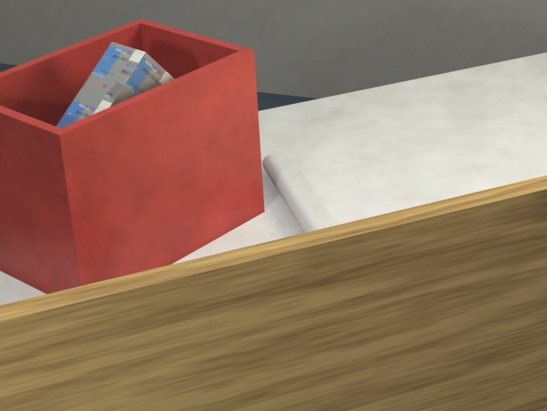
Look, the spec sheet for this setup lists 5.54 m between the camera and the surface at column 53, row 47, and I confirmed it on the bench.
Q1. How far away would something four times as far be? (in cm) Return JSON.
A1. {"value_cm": 2216}

